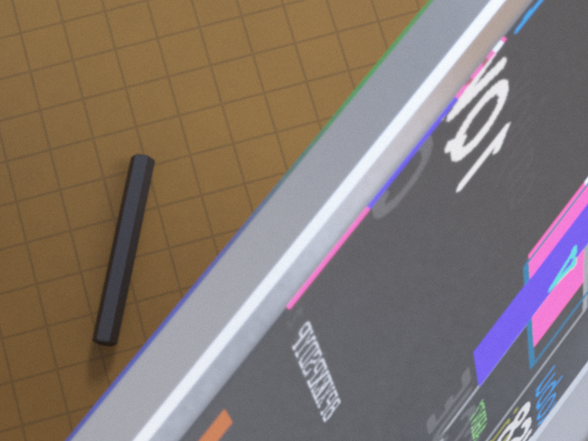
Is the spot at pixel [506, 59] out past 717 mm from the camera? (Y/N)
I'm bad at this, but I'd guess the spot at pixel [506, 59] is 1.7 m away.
N.

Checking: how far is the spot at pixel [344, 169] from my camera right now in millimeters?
About 208 mm.

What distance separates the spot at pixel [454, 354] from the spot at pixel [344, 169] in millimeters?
About 86 mm.

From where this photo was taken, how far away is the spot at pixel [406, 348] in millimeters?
About 262 mm.

